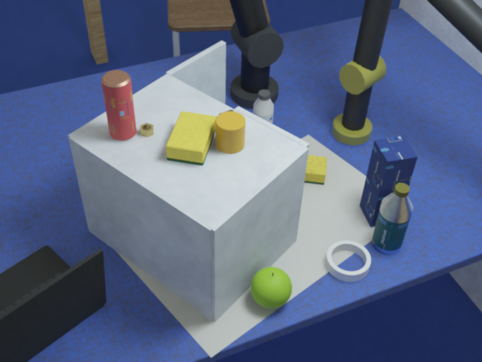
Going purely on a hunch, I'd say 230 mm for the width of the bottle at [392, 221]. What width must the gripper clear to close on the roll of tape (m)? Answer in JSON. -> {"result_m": 0.09}
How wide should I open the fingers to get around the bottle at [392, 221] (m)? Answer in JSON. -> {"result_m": 0.06}
